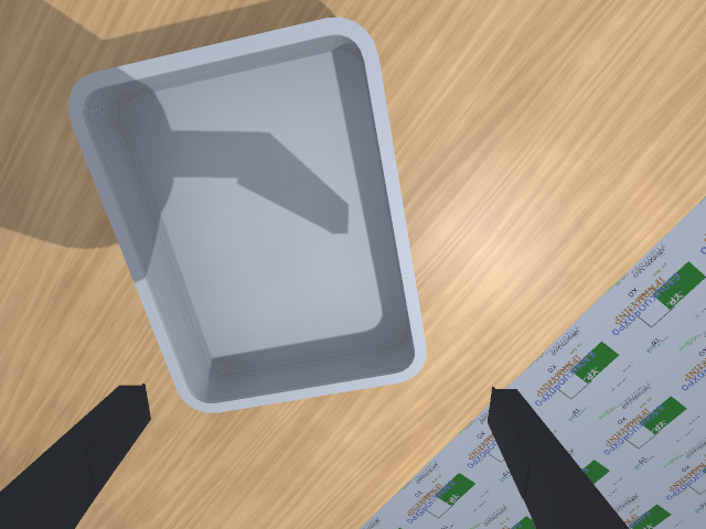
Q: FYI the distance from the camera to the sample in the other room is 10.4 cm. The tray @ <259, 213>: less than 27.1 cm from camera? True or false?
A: True.
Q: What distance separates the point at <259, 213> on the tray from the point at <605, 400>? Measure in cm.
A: 124.1 cm.
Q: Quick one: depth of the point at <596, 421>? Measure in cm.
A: 115.1 cm.
